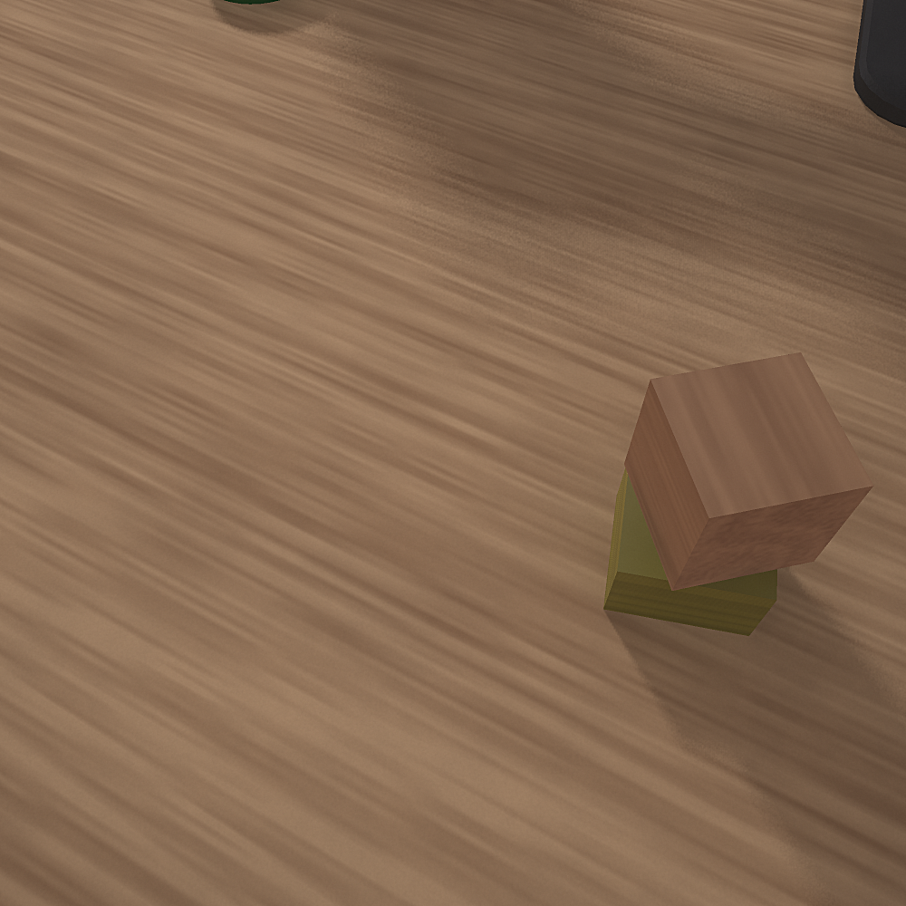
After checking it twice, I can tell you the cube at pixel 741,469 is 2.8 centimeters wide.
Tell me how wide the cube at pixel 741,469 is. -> The answer is 2.8 centimeters.
